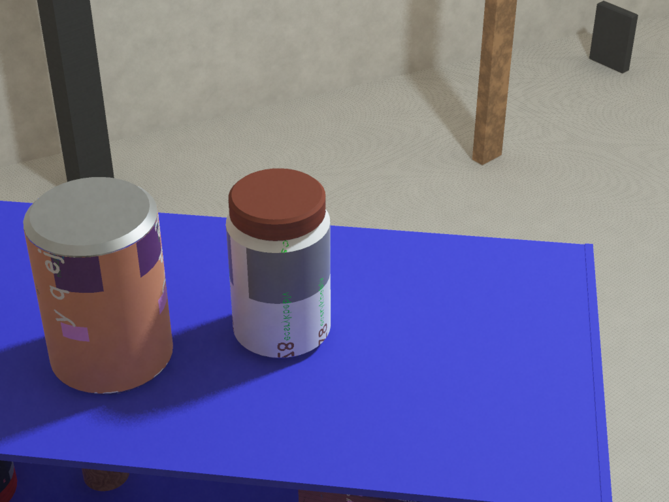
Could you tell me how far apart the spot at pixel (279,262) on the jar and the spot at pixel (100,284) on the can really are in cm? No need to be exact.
It comes to 10 centimetres.
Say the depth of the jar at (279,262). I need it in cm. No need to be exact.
The jar at (279,262) sits about 67 centimetres away.
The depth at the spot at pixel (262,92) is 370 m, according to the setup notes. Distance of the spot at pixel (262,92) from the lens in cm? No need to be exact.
About 370 centimetres, going by the photo. Is 370 m a typo?
